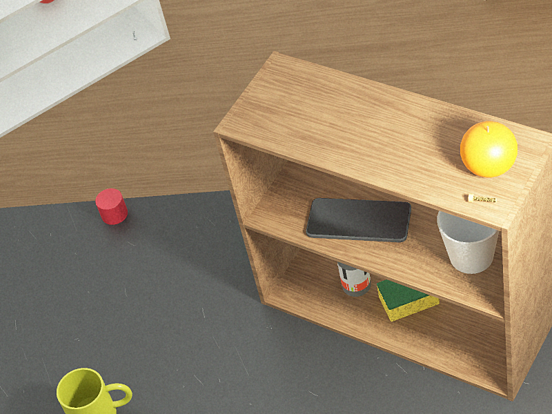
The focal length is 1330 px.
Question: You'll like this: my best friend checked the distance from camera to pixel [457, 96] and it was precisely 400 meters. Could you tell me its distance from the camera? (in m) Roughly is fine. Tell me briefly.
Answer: That 400 meters doesn't fit this picture. I'd estimate 3.5 meters.

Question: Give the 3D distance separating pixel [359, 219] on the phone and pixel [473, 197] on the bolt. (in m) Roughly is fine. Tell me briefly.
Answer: My estimate is 0.3 meters.

